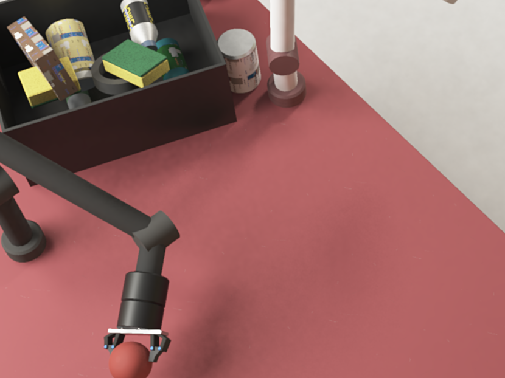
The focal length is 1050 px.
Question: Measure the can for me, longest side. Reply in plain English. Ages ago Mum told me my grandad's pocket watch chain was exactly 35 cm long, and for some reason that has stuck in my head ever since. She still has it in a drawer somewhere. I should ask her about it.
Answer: Around 12 cm, longest side.

